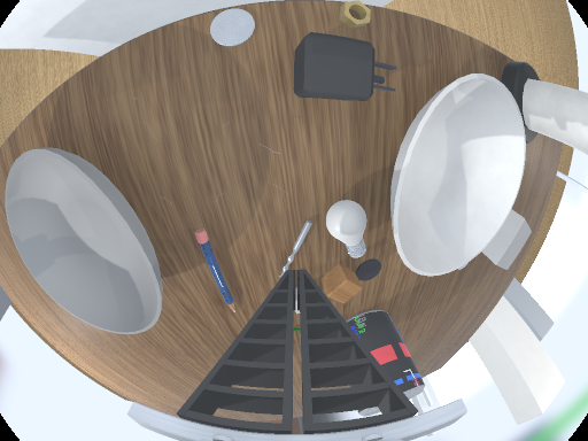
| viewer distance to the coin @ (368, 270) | 18.8cm |
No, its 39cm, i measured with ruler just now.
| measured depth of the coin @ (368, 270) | 39cm |
